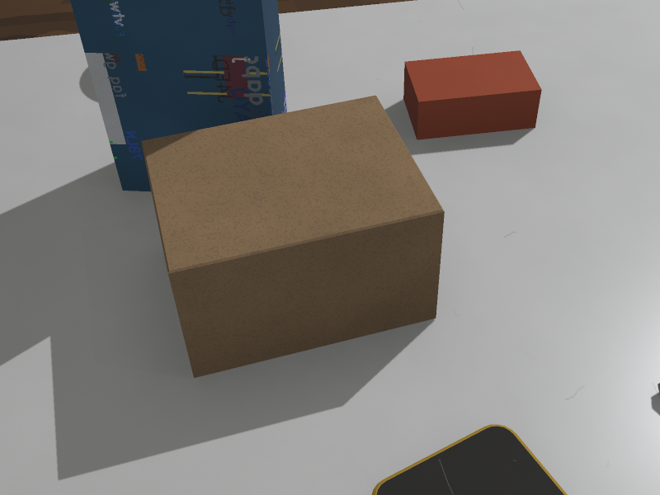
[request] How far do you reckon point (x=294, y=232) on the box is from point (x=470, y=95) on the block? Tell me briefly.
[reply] Somewhere around 18.9 centimeters.
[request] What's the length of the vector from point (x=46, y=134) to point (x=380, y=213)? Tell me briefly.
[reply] About 26.6 centimeters apart.
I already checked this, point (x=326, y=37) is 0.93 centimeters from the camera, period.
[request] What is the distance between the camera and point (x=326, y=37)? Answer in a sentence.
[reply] That 0.93 centimeters doesn't fit this picture. I'd estimate 58.7 centimeters.
